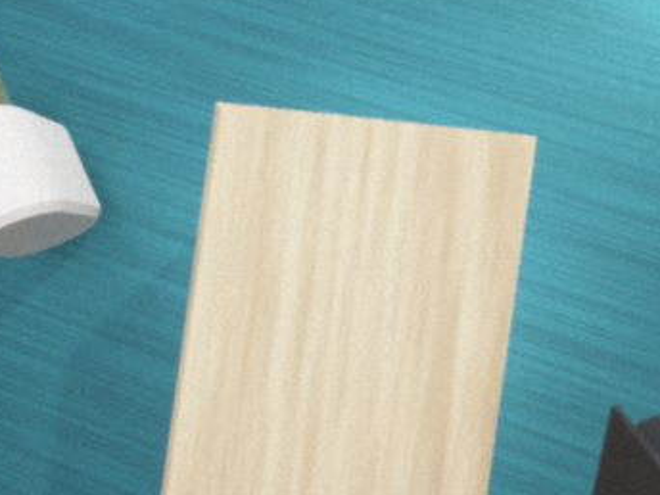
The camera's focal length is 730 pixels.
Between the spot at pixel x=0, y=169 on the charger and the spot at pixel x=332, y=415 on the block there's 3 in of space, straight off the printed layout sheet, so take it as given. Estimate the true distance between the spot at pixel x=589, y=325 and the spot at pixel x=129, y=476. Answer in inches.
Roughly 4 in
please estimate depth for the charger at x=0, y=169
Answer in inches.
Roughly 5 in
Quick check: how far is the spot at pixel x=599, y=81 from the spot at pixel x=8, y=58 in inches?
Roughly 5 in
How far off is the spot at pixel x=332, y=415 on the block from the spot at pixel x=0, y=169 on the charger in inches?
3 in
